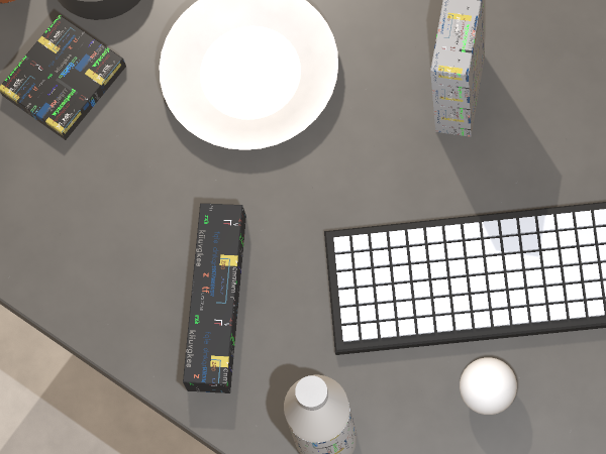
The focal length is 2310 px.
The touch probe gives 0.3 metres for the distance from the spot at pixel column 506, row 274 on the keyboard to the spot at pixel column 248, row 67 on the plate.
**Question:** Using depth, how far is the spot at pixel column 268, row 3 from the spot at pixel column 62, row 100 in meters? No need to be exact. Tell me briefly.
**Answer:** It comes to 0.2 metres.

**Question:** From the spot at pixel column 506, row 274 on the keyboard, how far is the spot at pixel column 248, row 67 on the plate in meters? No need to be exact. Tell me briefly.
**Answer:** According to the information above, 0.3 metres.

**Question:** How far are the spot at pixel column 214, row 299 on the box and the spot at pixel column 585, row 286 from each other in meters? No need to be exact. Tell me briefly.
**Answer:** I get 0.3 metres.

